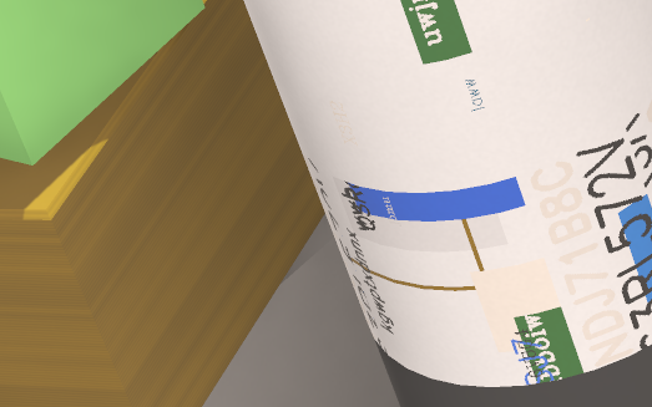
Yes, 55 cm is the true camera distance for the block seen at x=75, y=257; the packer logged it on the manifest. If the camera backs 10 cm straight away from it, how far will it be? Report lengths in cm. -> 65 cm
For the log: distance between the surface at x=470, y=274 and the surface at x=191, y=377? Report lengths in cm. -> 4.8 cm
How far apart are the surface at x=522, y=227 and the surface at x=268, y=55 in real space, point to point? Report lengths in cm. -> 4.3 cm
